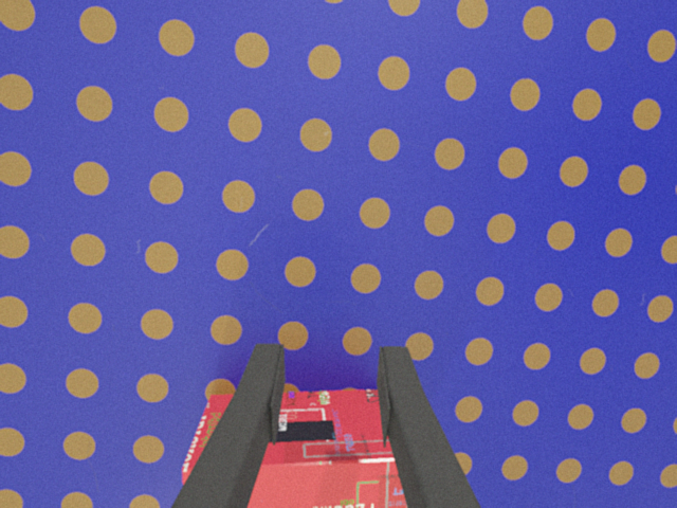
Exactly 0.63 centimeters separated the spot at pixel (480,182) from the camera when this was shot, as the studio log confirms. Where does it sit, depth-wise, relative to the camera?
I think there's been a mix-up: it looks like 25 centimeters, not 0.63 centimeters.
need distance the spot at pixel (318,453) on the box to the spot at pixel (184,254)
13 centimeters
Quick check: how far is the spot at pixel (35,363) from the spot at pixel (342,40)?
24 centimeters
